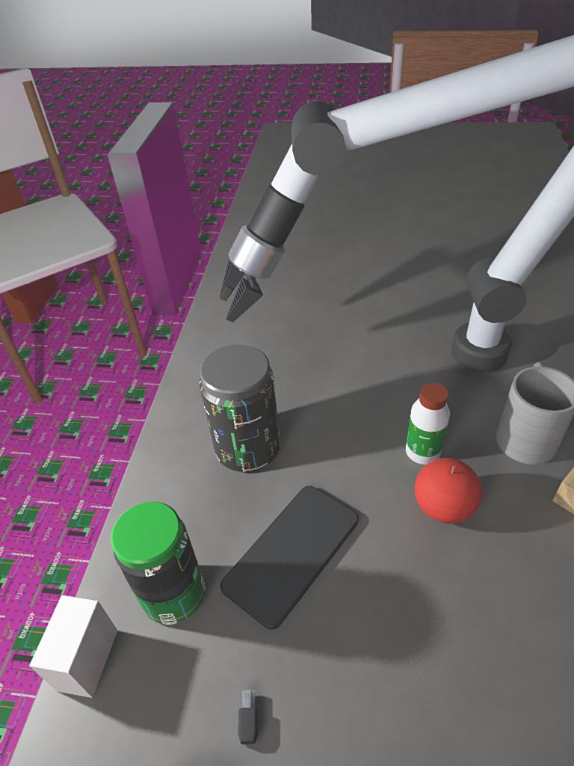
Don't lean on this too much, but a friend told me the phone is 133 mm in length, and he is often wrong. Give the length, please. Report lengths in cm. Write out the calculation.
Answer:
Depth ≈ 61.3 cm
Endpoints: (245, 610), (331, 498)
Size in the image = sqrt((331 - 245)^2 + (610 - 498)^2) = 141 px
Focal length ≈ 570 px
Real size = depth * size in the image / focal length = 61.3 * 141 / 570 = 15.2 cm
